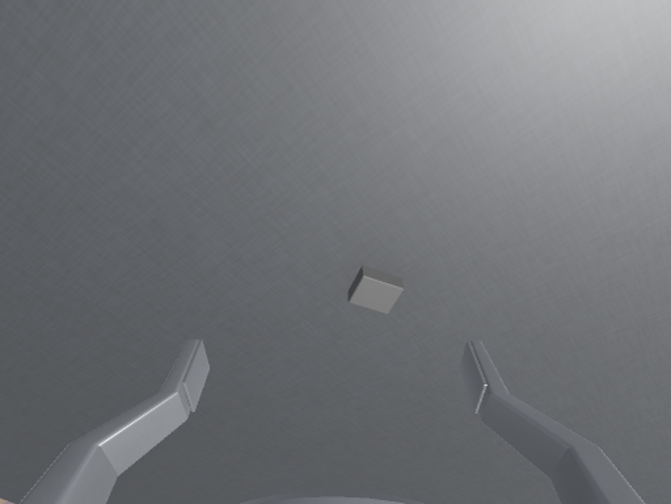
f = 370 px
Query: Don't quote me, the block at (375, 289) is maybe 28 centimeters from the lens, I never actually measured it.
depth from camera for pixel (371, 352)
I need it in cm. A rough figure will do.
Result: About 28 centimeters
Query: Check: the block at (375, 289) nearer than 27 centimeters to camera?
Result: Yes
